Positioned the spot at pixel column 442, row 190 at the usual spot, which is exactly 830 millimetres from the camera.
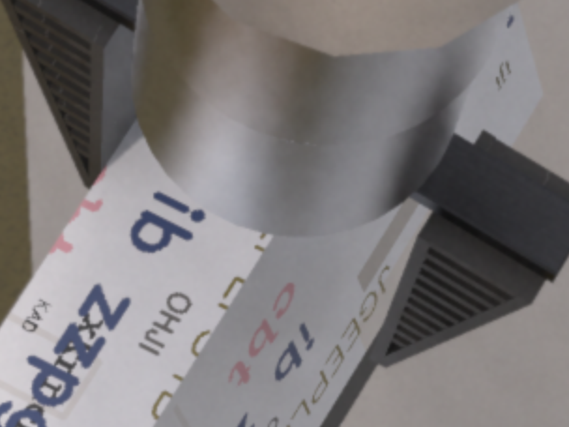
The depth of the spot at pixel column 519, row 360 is 1707 millimetres.
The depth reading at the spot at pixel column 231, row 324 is 937 millimetres.
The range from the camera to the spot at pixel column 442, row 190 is 830 millimetres.
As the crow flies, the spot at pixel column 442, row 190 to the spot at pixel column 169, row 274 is 127 millimetres.
